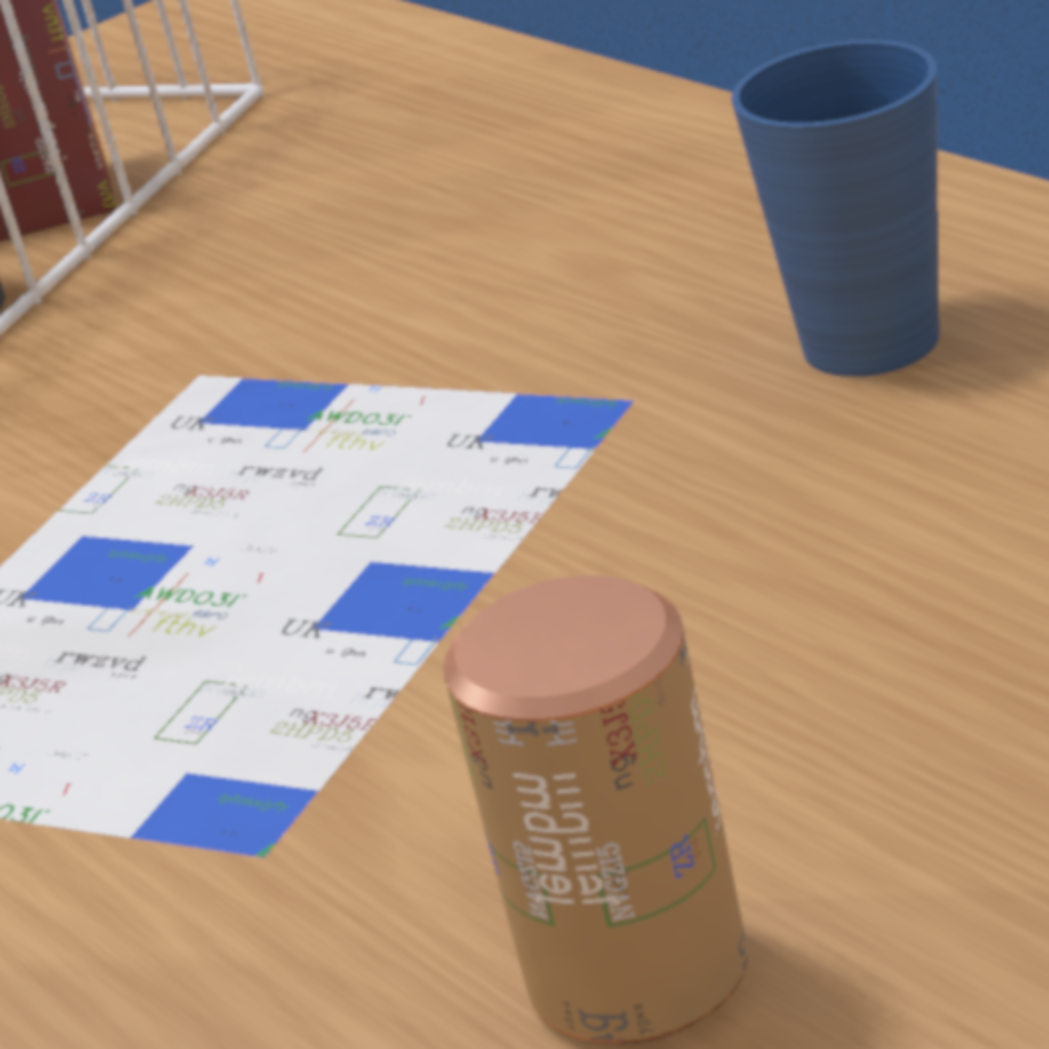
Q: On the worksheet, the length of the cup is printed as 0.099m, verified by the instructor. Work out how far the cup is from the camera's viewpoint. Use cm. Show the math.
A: True size ≈ 9.9 cm (given)
Edge pixels: (833, 44), (840, 375)
Size in pixels = sqrt((840 - 833)^2 + (375 - 44)^2) = 331 px
Focal length ≈ 2760 px
Depth = focal length * true size / size in pixels = 2760 * 9.9 / 331 = 82.5 cm
